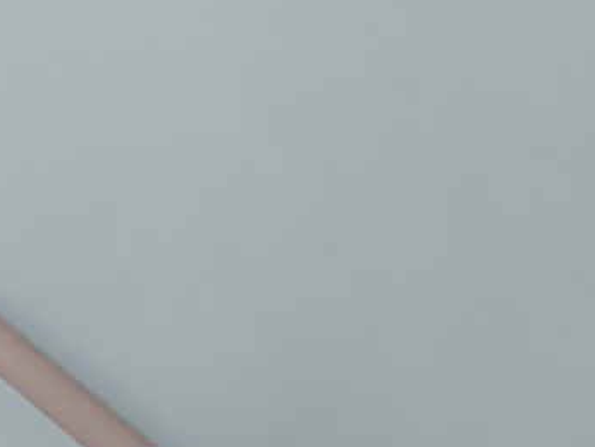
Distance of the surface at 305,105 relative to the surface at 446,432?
6 centimetres

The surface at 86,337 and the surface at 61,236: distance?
2 centimetres

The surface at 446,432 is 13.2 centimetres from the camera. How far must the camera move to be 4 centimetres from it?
9.2 centimetres

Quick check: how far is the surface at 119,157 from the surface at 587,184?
7.9 centimetres

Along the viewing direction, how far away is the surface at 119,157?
13.8 centimetres

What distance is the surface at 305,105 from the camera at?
13 centimetres

